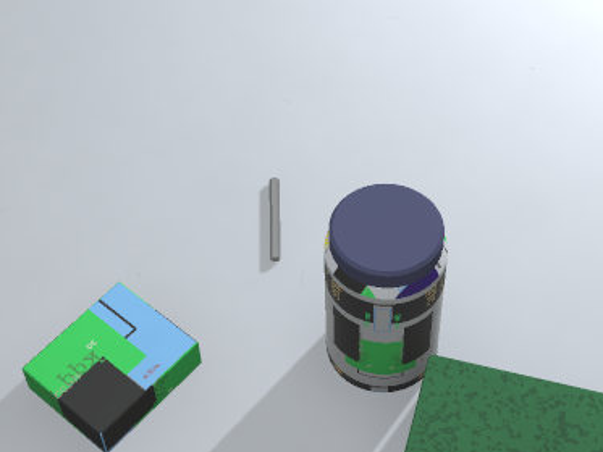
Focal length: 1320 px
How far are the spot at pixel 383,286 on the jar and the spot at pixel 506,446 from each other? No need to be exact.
My estimate is 0.12 metres.
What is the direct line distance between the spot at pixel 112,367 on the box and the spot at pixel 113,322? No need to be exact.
0.03 metres
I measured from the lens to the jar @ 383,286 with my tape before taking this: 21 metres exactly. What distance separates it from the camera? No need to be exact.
Roughly 0.71 metres. The 21 metres figure must have the wrong number or unit.
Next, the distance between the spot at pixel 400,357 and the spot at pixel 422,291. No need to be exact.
It comes to 0.06 metres.
